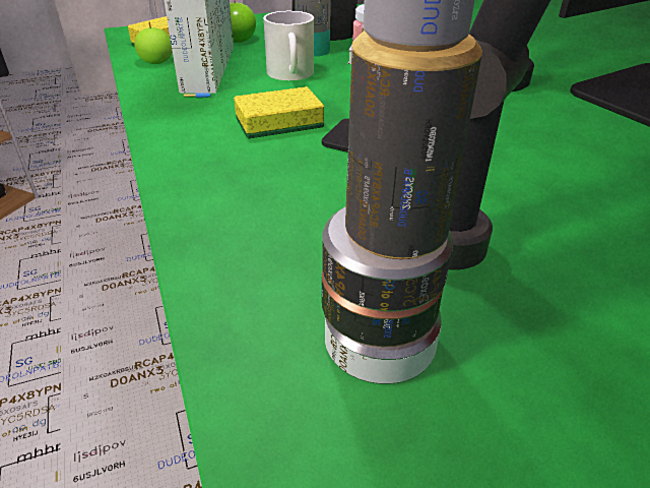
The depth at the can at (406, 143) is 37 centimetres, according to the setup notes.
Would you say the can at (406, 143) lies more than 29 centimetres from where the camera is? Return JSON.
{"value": true}
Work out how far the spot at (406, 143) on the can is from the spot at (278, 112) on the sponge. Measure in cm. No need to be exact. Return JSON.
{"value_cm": 58}
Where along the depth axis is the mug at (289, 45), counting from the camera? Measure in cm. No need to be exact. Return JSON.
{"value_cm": 106}
